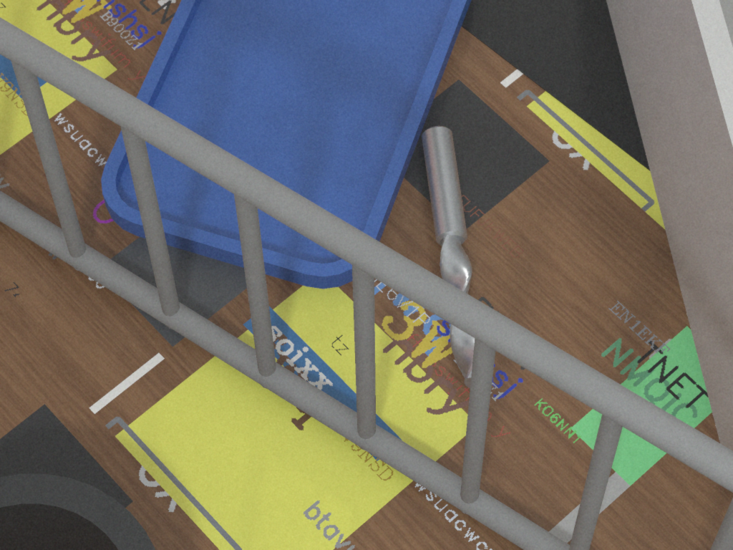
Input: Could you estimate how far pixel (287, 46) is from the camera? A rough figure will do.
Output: ~82 centimetres
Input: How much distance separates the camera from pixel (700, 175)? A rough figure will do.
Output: ~71 centimetres
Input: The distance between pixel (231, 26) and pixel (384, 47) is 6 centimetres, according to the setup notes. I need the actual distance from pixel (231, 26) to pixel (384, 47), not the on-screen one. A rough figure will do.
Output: 6 centimetres
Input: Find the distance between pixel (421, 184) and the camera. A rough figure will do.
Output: ~73 centimetres
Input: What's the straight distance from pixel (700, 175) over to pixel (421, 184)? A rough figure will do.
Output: ~12 centimetres
